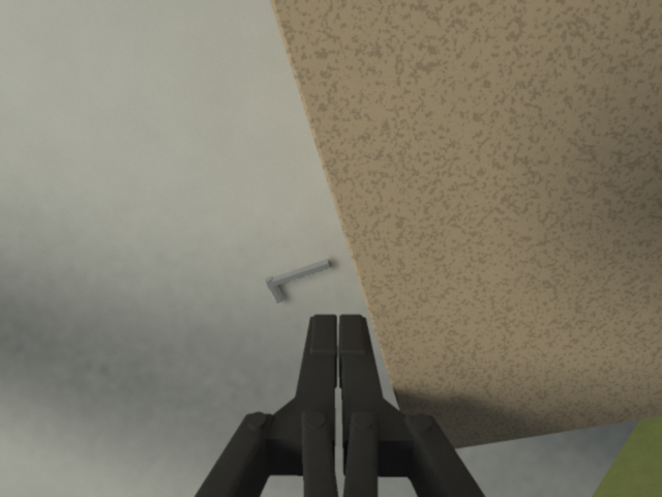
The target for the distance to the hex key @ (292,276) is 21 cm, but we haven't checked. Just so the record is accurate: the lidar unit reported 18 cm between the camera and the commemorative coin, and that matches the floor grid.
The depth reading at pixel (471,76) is 7 cm.
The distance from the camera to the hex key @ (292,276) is 18 cm.
